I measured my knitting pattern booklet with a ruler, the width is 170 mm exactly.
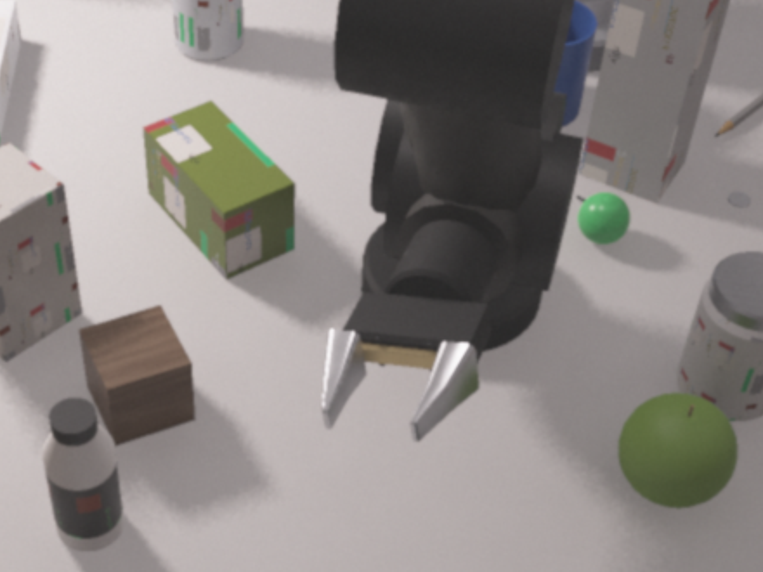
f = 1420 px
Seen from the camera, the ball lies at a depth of 1150 mm.
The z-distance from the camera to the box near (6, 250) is 1015 mm.
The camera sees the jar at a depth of 986 mm.
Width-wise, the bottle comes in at 44 mm.
